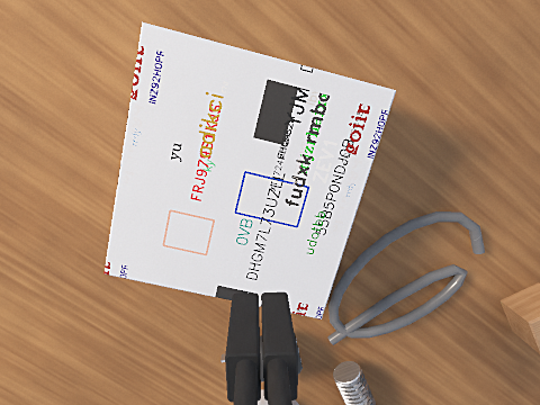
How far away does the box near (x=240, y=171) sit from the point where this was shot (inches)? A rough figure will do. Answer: 7 in
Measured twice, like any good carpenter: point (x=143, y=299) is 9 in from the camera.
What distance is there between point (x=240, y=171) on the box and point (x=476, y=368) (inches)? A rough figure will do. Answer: 9 in
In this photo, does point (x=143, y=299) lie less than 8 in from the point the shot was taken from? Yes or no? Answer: No
